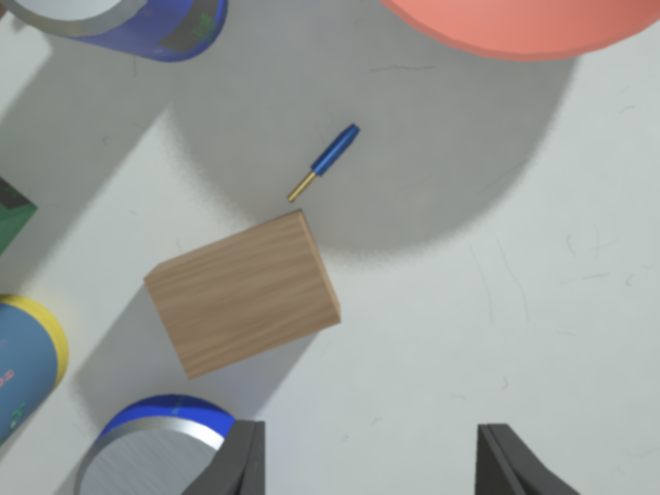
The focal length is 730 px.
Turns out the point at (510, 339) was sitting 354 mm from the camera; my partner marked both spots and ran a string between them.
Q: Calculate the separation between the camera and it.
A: 354 mm
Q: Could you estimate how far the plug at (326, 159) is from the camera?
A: 329 mm
